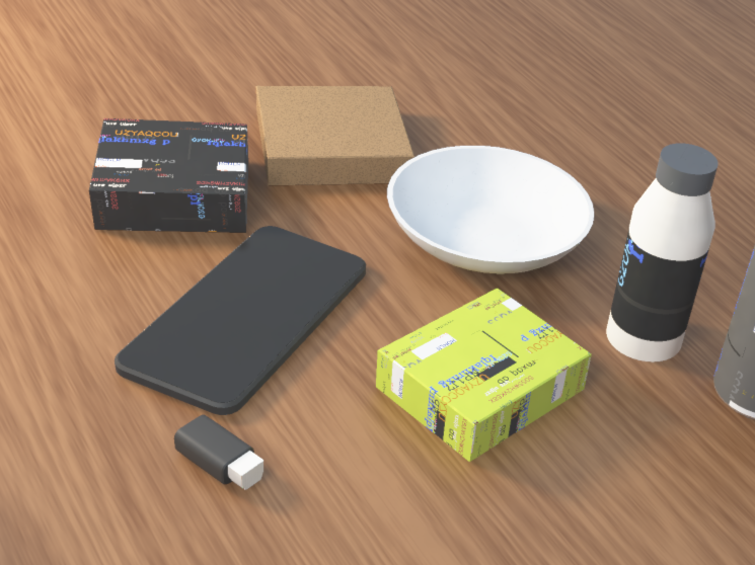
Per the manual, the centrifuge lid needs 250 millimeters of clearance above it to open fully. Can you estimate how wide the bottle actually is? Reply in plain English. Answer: Approximately 43 millimeters.
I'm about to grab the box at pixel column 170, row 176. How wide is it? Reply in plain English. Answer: Probably around 86 millimeters.
